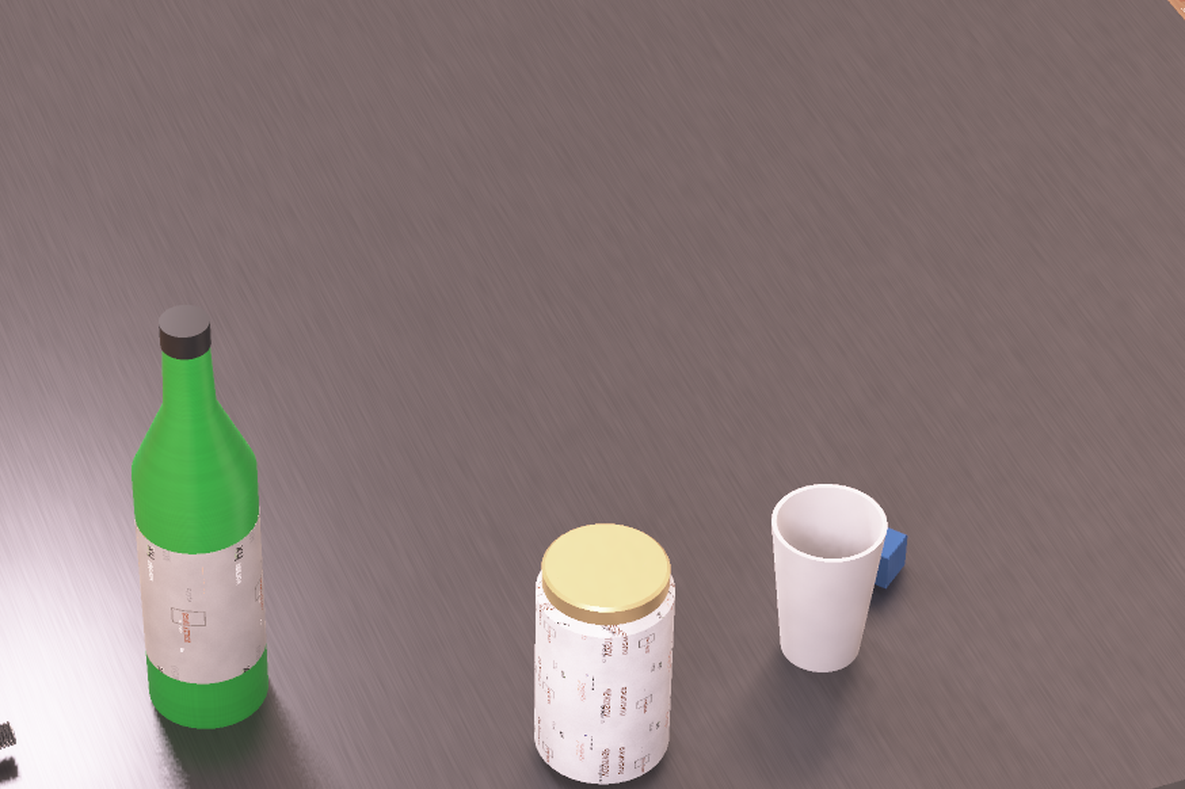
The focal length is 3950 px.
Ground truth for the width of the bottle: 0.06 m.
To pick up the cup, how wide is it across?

about 0.05 m

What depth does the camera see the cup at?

about 1.96 m

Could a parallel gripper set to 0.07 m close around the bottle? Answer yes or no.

yes

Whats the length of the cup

about 0.1 m

